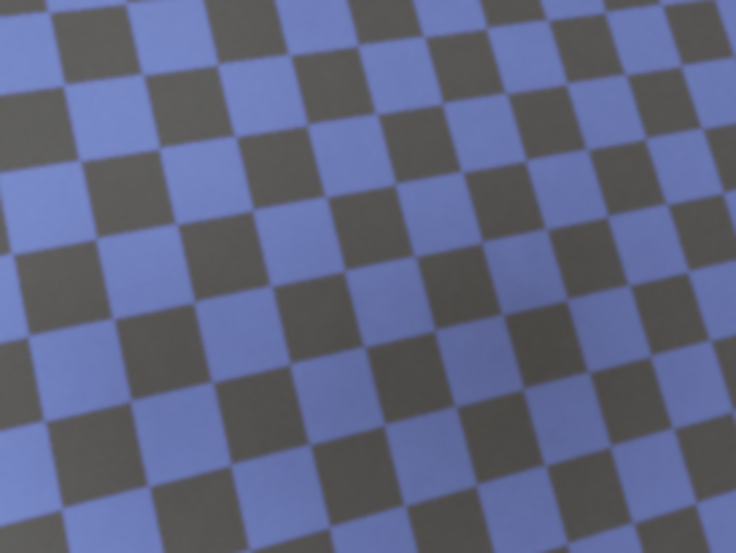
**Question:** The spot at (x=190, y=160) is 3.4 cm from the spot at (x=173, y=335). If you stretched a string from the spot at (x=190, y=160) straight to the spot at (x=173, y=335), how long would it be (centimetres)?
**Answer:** You said it's 3.4 cm.

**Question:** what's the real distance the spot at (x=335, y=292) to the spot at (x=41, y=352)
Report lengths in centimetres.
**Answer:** Straight line: 5.6 cm.

